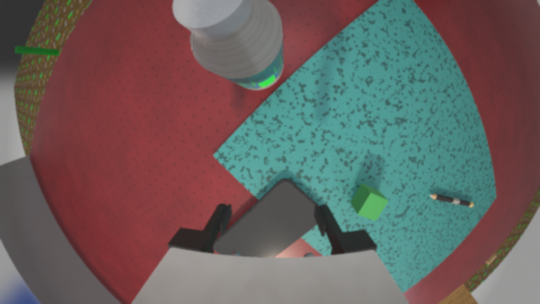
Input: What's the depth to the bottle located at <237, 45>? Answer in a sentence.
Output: I'd say 77 mm.
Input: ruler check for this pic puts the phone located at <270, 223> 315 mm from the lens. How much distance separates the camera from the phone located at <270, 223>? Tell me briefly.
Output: 315 mm from the camera.
